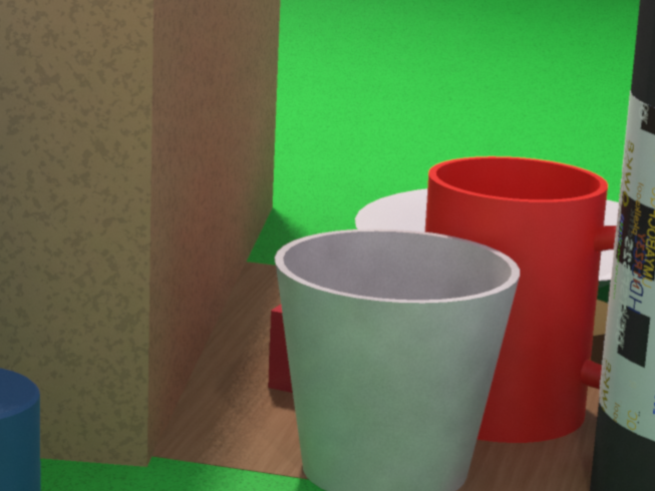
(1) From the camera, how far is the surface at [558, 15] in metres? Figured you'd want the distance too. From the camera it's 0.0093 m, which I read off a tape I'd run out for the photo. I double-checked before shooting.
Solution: 0.0093 m can't be right. It looks like about 1.779 m.
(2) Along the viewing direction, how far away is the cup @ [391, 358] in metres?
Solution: 0.595 m
